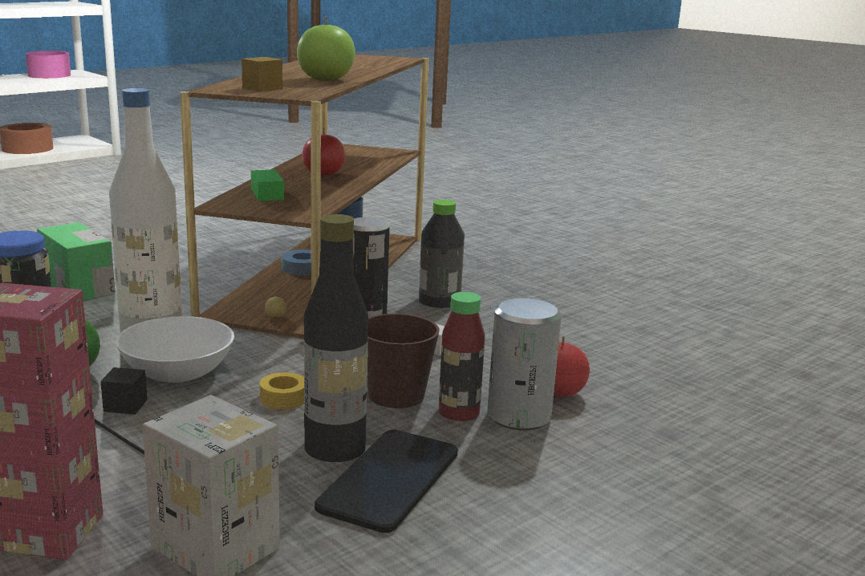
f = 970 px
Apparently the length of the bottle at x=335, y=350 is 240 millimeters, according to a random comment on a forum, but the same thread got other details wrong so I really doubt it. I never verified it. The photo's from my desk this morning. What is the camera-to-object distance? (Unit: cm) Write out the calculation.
Actual size ≈ 23.6 cm
Opposite edges: (336, 214), (336, 461)
Apparent size = 461 - 214 = 247 px
Distance from the camera = focal length * actual size / apparent size = 970 * 23.6 / 247 = 92.7 cm
